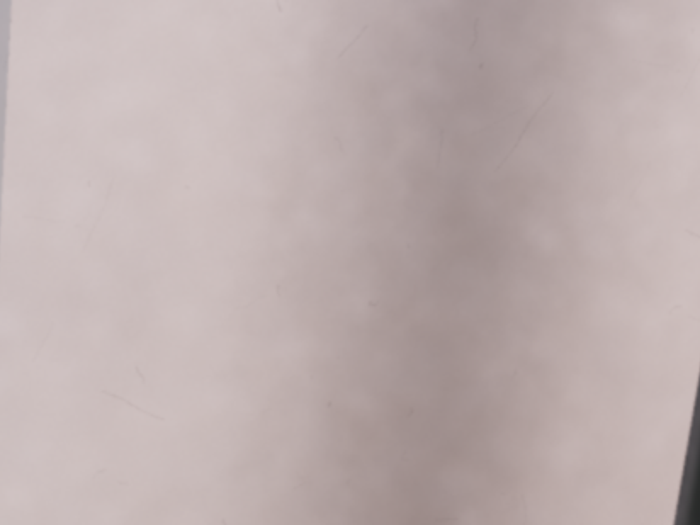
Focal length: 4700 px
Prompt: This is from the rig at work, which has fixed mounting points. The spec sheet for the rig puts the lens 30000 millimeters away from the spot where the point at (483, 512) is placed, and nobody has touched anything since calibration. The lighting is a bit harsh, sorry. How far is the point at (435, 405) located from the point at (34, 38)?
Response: About 162 millimeters.

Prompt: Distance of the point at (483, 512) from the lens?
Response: That 30000 millimeters doesn't fit this picture. I'd estimate 1071 millimeters.

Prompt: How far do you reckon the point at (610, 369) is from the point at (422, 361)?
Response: About 55 millimeters.

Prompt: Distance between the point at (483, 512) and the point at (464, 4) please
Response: About 143 millimeters.

